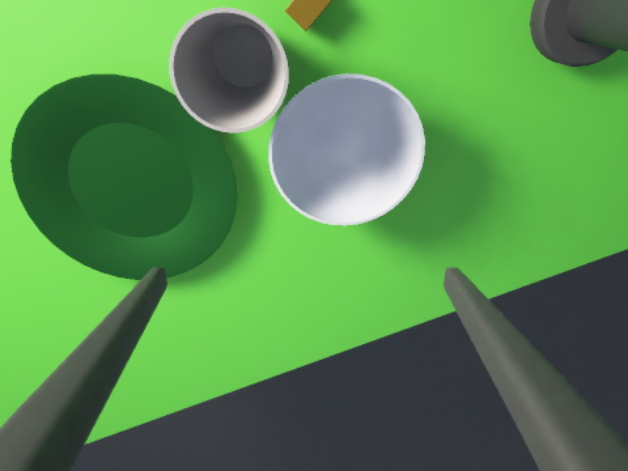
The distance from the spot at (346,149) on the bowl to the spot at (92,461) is 207.5 centimeters.
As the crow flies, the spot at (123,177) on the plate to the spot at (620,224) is 55.1 centimeters.
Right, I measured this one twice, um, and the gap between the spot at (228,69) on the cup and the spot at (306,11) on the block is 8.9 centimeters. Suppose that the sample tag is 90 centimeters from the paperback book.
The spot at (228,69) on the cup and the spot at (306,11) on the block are 8.9 centimeters apart.
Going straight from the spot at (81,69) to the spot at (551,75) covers 44.4 centimeters.
